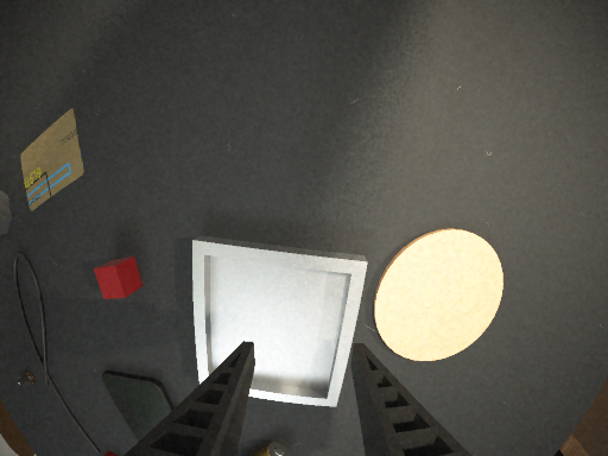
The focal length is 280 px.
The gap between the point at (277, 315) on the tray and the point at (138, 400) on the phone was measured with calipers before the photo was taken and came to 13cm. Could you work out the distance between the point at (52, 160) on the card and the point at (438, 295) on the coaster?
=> 23.8cm.
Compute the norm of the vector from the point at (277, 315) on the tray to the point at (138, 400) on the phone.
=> 13cm.
